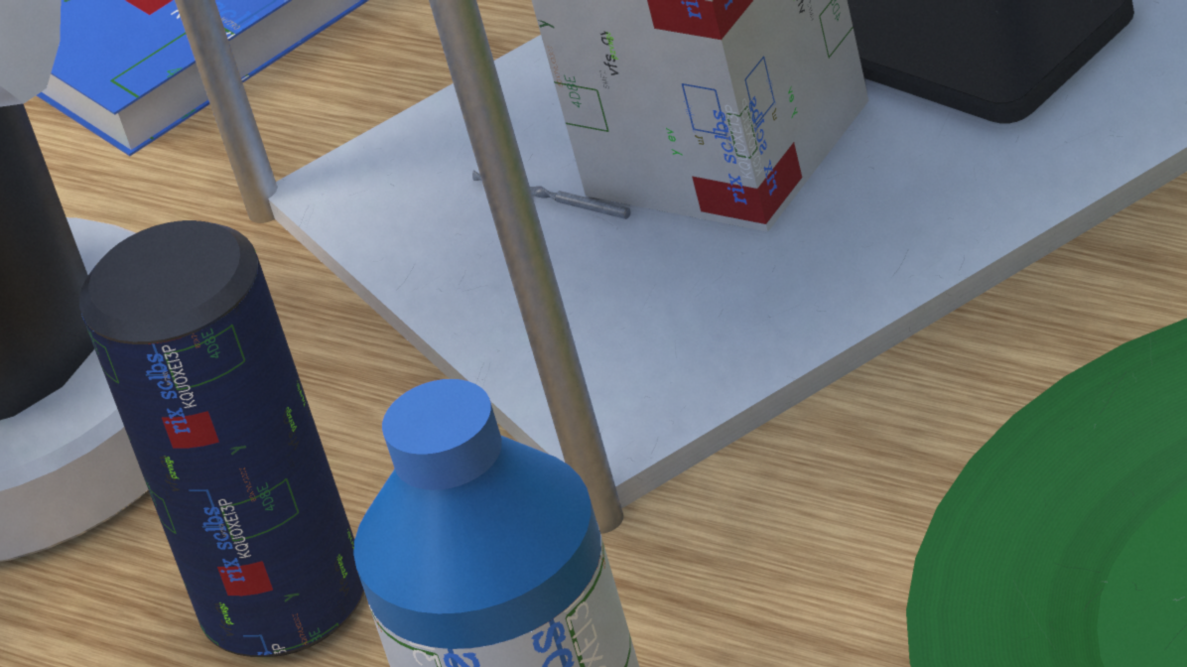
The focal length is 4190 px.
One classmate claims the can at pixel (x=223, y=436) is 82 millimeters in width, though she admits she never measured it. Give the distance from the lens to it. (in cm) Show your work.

Actual span ≈ 5.2 cm
Opposite edges: (141, 470), (309, 407)
Span in pixels = √((309 - 141)² + (470 - 407)²) = 179 px
Depth = focal length · actual span / span in pixels = 4190 · 5.2 / 179 = 121.7 cm
